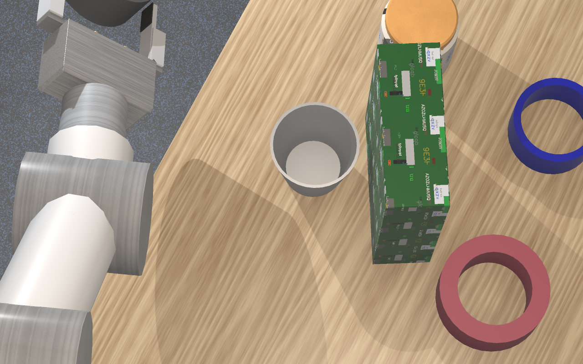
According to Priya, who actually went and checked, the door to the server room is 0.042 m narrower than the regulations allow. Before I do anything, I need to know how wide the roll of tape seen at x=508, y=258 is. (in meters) about 0.1 m
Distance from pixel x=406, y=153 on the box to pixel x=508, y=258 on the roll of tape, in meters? about 0.2 m
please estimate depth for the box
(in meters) about 1.7 m
